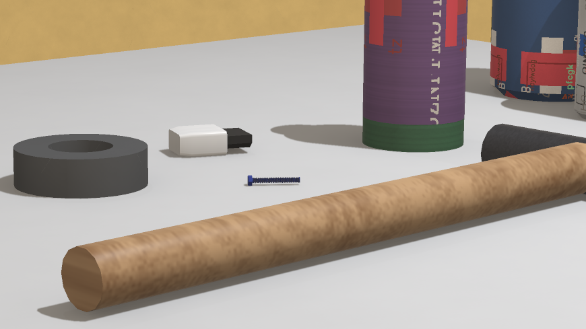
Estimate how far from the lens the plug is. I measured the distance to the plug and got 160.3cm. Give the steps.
Depth = 160.3 cm (given)
So the depth is 160.3 cm.
